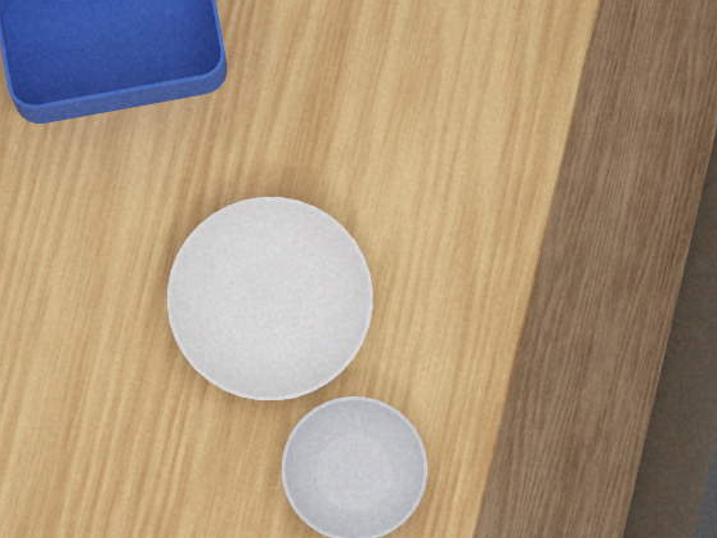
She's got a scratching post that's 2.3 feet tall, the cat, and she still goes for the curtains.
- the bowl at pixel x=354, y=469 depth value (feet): 10.9
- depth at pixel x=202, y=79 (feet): 10.8
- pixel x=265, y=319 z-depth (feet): 10.9
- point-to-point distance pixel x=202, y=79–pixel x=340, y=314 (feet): 0.7
